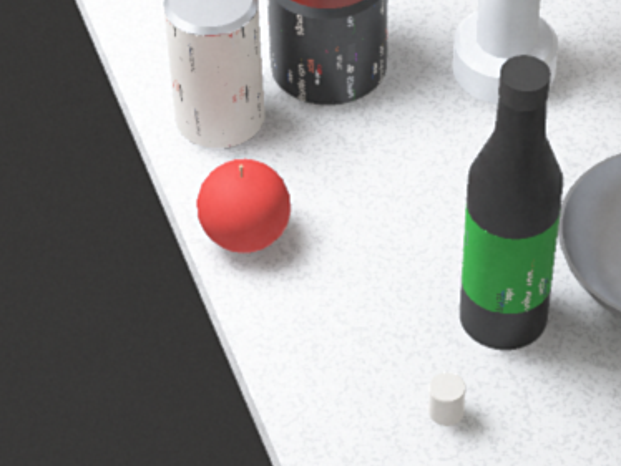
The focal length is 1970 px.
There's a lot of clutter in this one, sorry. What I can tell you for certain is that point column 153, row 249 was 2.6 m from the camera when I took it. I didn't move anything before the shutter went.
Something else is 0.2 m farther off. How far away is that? 2.8 m
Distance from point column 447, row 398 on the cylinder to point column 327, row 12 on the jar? 0.3 m
